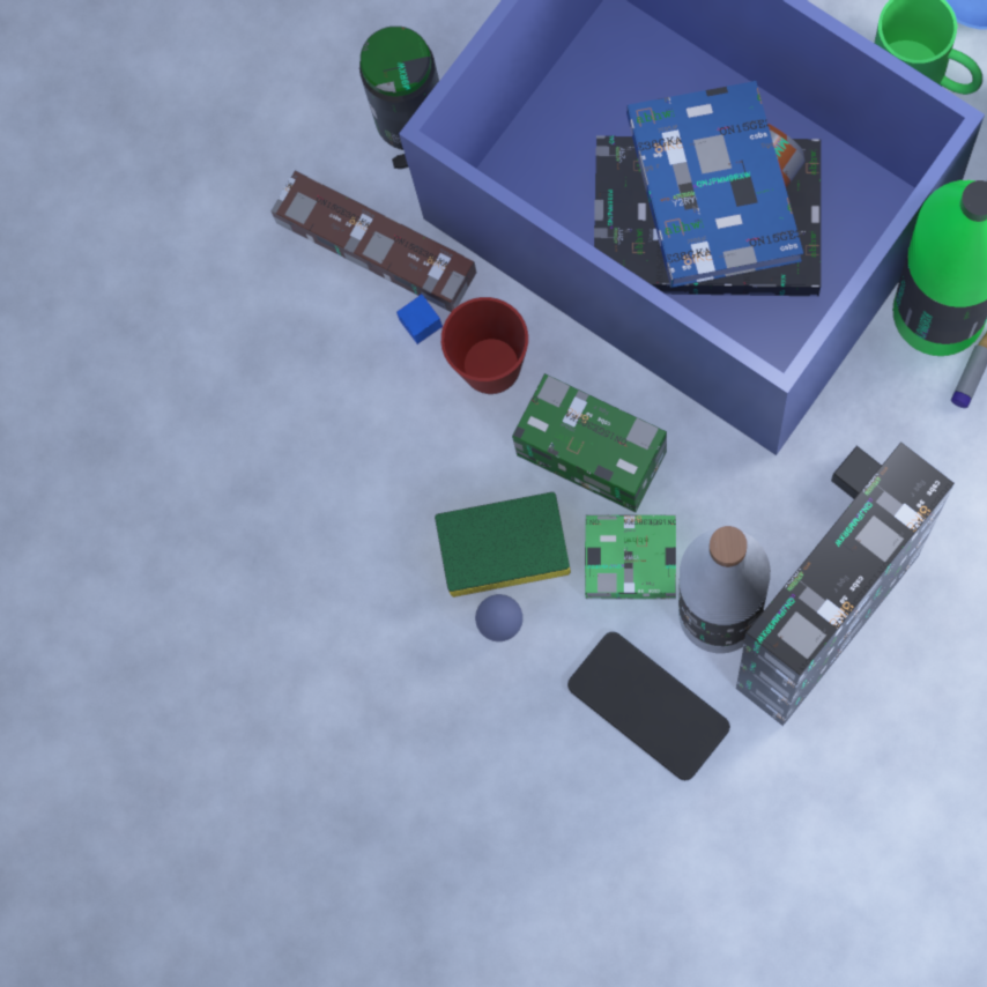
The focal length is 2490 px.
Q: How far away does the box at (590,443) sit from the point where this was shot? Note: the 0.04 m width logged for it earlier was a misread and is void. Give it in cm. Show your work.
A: Actual size ~ 7.8 cm
Opposite edges: (571, 481), (608, 403)
Size in pixels = sqrt((608 - 571)**2 + (481 - 403)**2) = 86 px
Depth = focal length * actual size / size in pixels = 2490 * 7.8 / 86 = 225.8 cm
